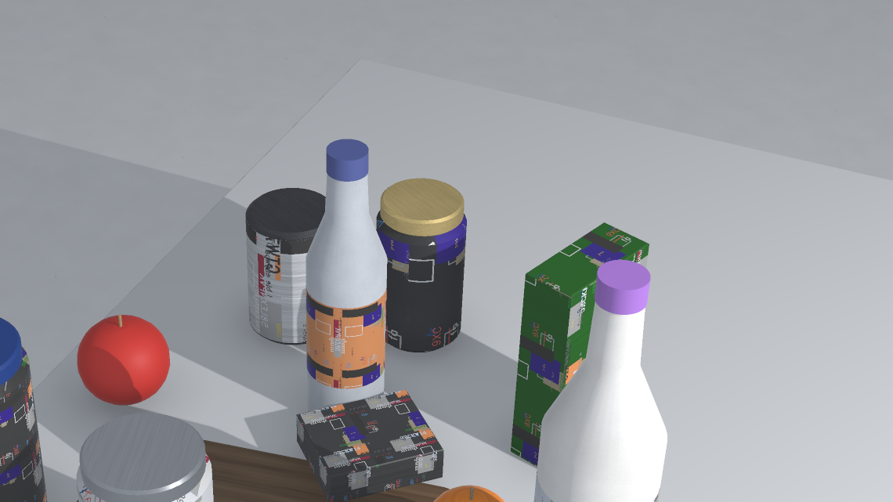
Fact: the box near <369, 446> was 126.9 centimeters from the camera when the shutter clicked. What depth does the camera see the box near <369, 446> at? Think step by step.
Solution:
Distance ~ 126.9 cm (given)
Answer: 126.9 cm
